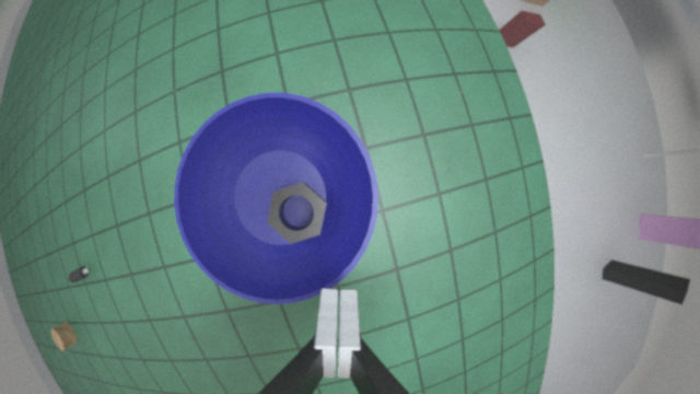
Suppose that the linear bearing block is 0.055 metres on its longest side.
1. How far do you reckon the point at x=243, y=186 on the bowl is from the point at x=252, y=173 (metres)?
0.011
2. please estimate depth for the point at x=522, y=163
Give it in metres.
0.184
